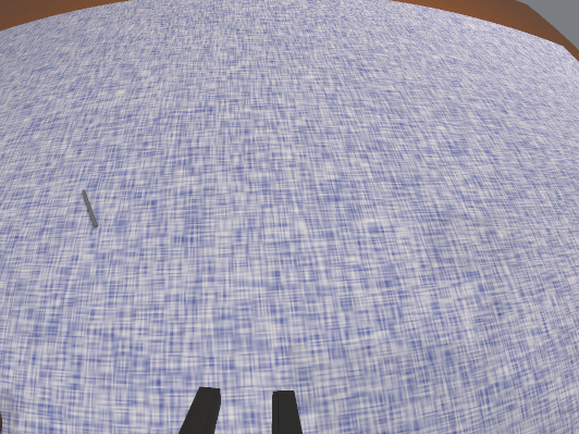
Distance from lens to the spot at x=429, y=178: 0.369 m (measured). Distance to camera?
0.369 m.
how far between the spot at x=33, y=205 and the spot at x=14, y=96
I get 0.248 m.
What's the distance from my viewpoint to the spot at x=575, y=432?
That's 0.219 m.
